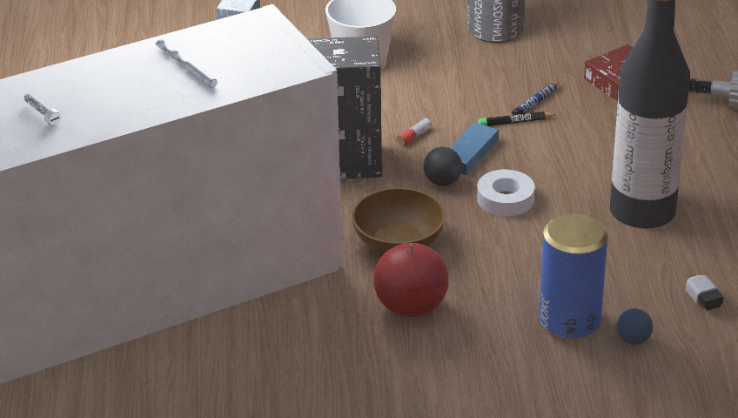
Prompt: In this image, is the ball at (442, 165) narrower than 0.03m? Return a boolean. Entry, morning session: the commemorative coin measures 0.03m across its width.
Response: False

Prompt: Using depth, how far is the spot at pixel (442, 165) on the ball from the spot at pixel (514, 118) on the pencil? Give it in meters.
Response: 0.17m

